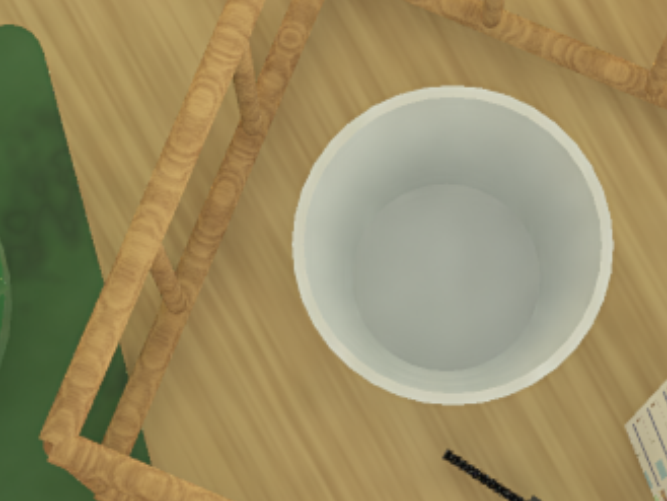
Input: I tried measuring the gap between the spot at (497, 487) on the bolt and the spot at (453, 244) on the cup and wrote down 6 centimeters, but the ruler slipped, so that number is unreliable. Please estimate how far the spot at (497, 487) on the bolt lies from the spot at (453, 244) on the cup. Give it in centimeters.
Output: Around 7.1 centimeters.
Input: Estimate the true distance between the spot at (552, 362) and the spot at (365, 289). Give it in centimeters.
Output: Around 10.7 centimeters.
